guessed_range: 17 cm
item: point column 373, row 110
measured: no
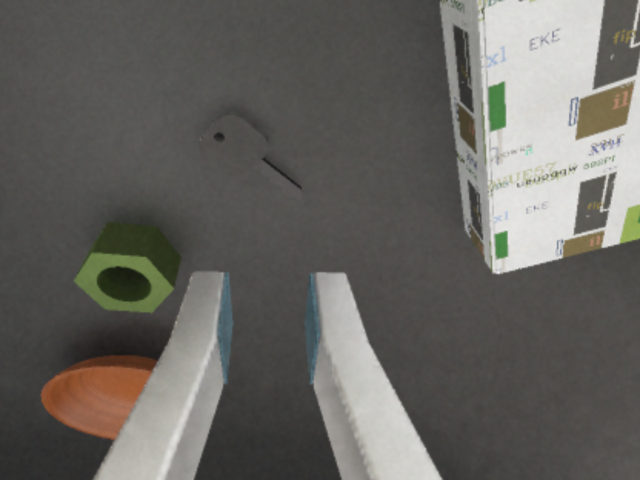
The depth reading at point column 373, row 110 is 14 cm.
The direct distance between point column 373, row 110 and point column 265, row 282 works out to 10 cm.
